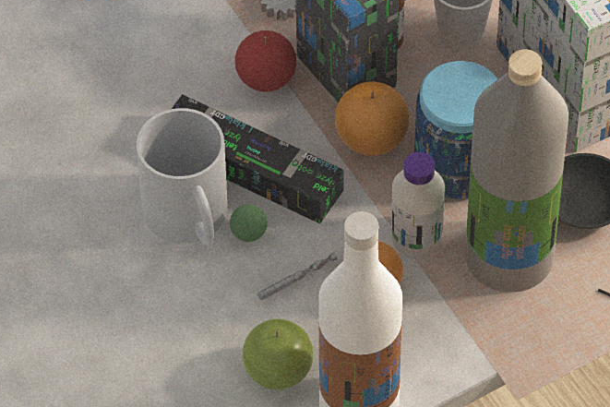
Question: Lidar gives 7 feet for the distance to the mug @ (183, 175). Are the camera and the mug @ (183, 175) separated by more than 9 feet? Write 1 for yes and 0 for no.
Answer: 0

